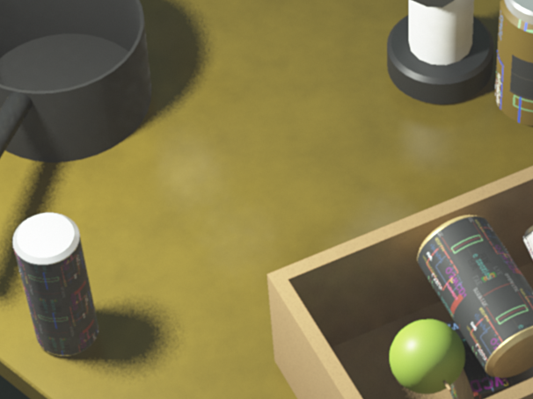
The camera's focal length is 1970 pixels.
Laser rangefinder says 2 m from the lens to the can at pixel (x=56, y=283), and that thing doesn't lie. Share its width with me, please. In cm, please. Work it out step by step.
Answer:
Depth ≈ 200.0 cm (from the question)
Edges: (25, 292), (87, 276)
Size in the image = √((87 − 25)² + (292 − 276)²) = 64 px
Real size = depth × size in the image / focal length = 200.0 × 64 / 1970 = 6.5 cm
